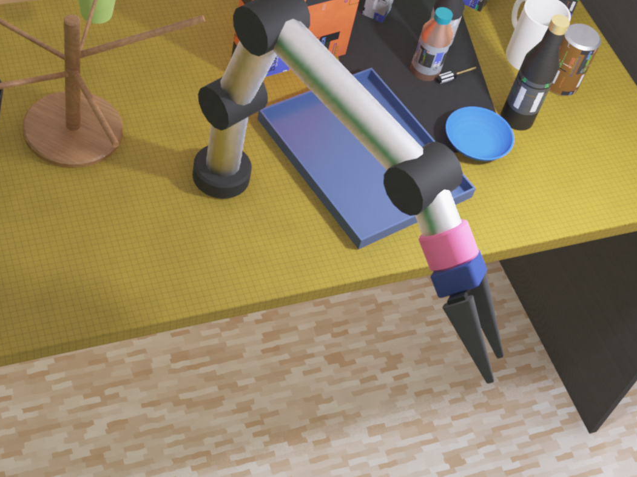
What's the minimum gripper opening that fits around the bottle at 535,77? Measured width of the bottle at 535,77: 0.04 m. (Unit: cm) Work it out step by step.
Actual size = 4.0 cm (your figure)
No estimate is needed, so the answer is 4.0 cm.
